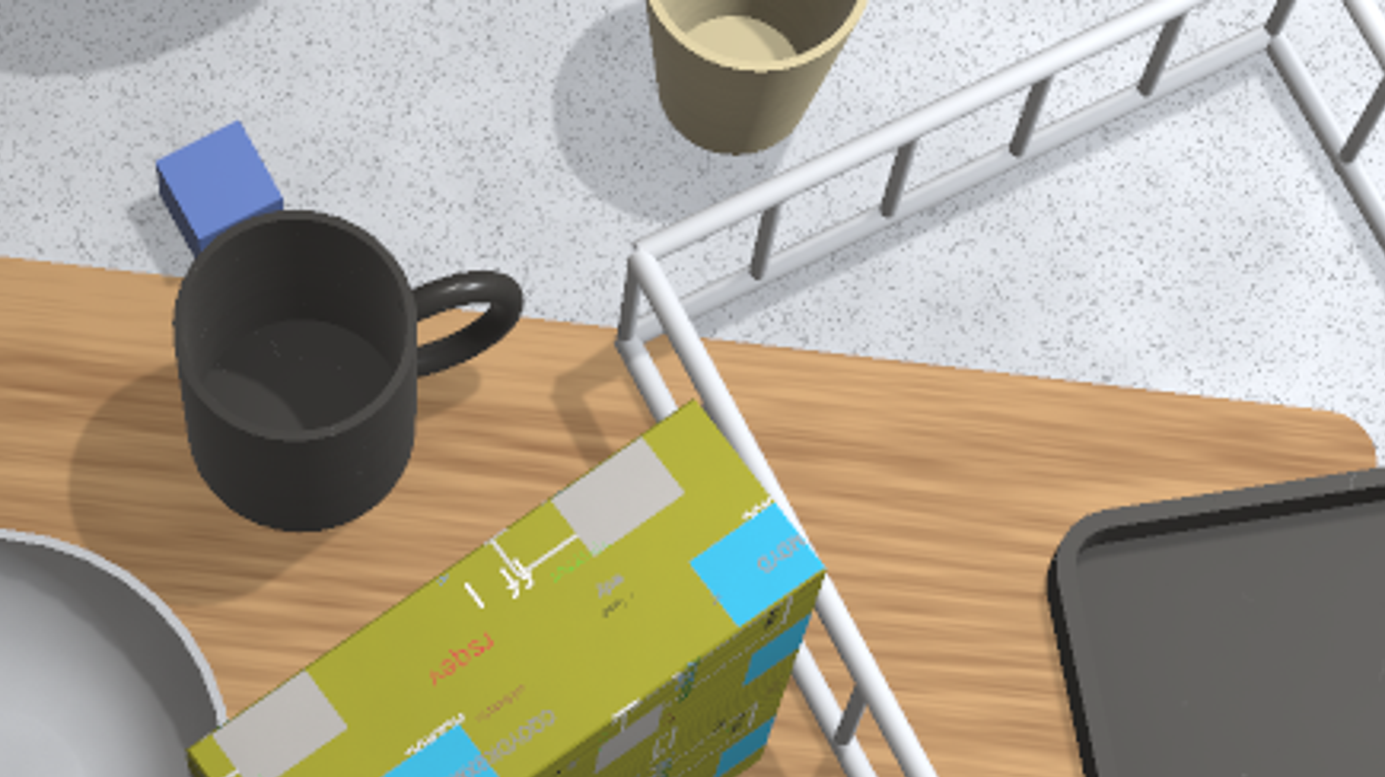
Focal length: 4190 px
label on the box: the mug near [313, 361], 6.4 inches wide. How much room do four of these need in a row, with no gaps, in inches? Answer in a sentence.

That comes to 25.6 inches.

